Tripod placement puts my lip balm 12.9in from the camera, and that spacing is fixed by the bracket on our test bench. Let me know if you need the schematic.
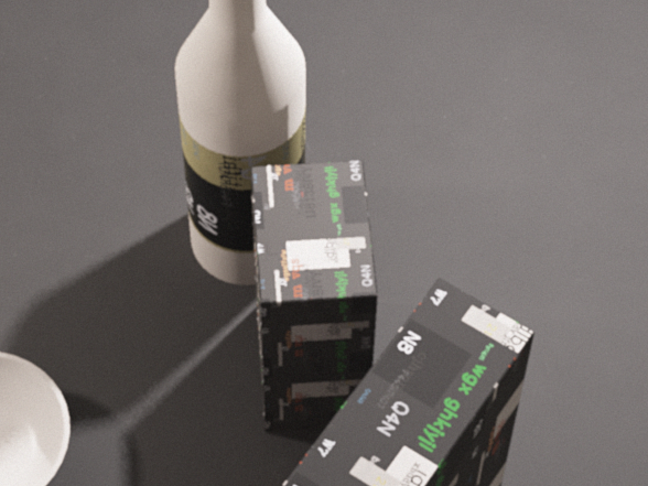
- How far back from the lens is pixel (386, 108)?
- 51.9in
